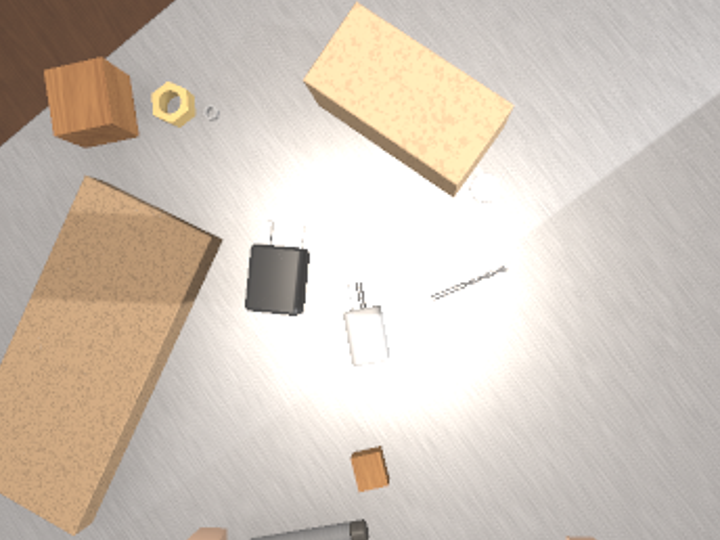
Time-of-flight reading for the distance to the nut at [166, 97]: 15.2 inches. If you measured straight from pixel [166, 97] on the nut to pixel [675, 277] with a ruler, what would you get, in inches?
13.5 inches.
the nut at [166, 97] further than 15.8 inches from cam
No.
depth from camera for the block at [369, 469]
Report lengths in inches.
14.1 inches.
